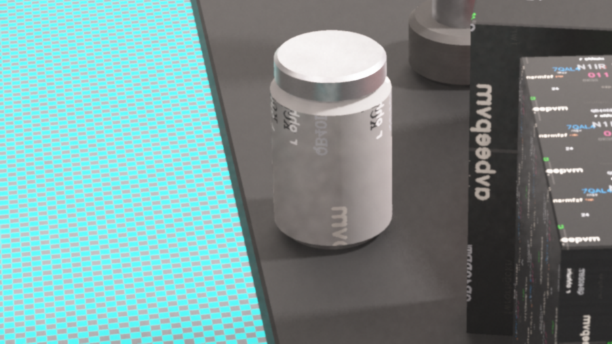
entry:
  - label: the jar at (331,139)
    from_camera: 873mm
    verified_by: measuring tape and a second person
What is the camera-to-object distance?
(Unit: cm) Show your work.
Distance from the camera: about 87.3 cm (from the question)
So the depth is 87.3 cm.
